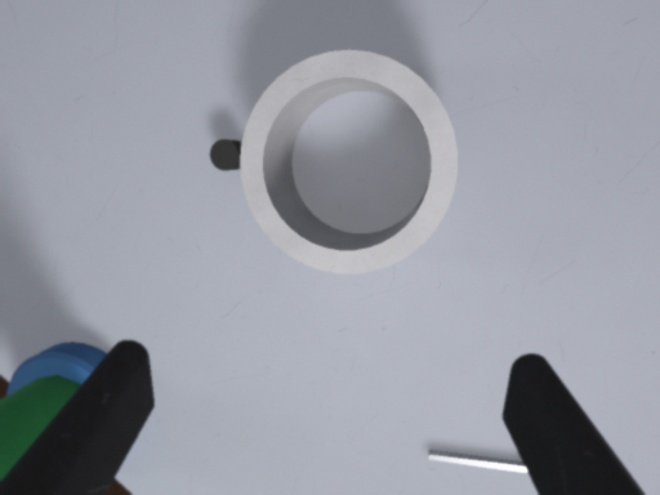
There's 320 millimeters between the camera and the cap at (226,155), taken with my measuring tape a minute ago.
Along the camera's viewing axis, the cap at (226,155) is 320 millimeters out.
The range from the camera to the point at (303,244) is 279 millimeters.
